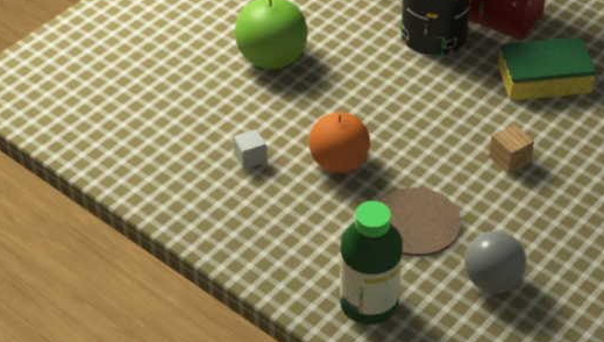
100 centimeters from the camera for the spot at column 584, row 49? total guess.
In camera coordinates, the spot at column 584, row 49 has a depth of 139.7 centimeters.
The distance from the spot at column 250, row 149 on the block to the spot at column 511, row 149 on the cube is 25.9 centimeters.
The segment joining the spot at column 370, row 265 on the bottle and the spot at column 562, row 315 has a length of 19.6 centimeters.
